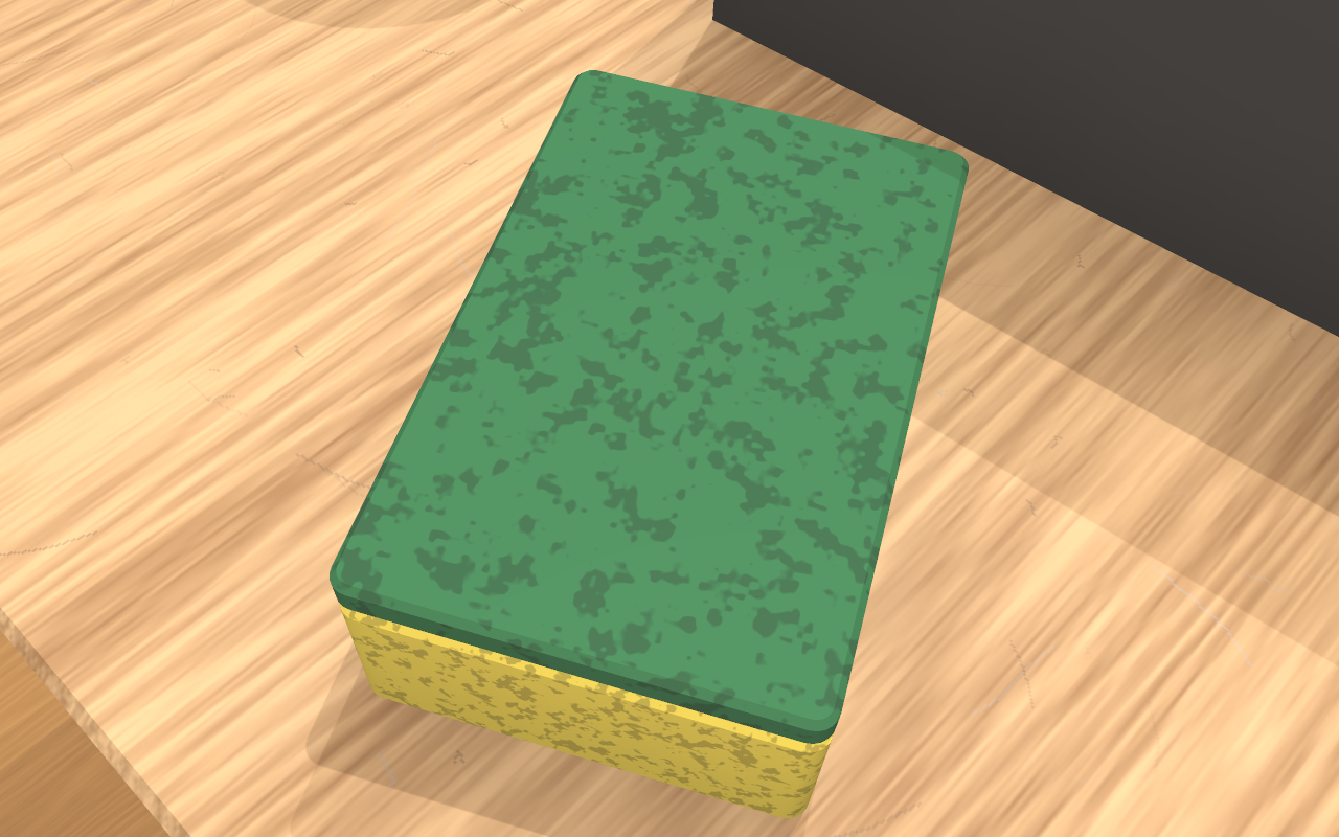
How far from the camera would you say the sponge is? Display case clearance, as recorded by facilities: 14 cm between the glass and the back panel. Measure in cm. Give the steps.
Actual size ≈ 6.5 cm
Edge pixels: (437, 355), (893, 492)
Size in the image = √((893 − 437)² + (492 − 355)²) = 476 px
Focal length ≈ 1330 px
Distance = focal length × actual size / size in the image = 1330 × 6.5 / 476 = 18.2 cm
